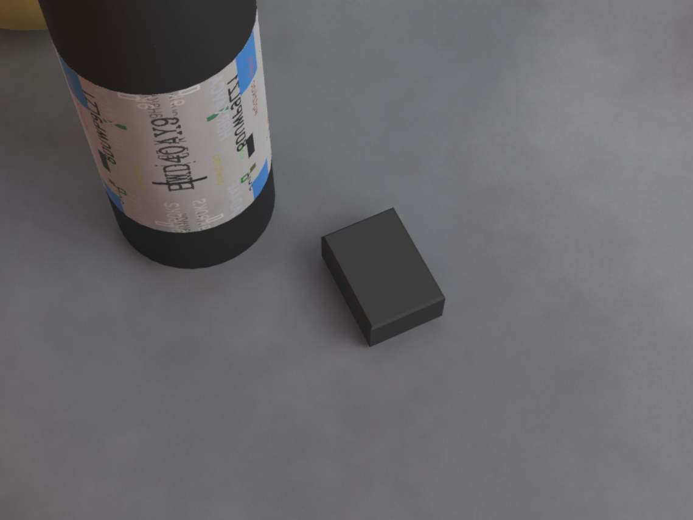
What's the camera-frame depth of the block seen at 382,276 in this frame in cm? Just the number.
56.2
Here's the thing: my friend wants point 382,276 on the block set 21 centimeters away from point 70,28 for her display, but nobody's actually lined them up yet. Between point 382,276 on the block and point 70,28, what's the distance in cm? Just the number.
20.8
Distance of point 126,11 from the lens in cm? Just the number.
40.7
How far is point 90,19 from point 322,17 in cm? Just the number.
27.3
